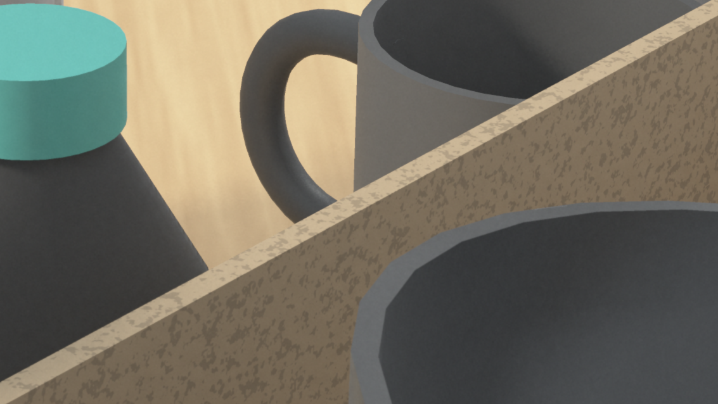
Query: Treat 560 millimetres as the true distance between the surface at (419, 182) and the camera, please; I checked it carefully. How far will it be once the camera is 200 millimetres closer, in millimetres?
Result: 360 millimetres
